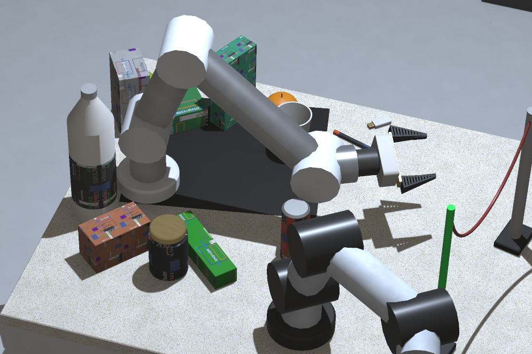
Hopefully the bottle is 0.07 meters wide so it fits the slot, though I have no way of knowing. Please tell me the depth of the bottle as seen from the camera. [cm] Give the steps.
Actual size ≈ 8.6 cm
Opposite edges: (69, 153), (115, 151)
Size in the image = √((115 − 69)² + (153 − 151)²) = 46 px
Focal length ≈ 2070 px
Distance = focal length × actual size / size in the image = 2070 × 8.6 / 46 = 387.0 cm
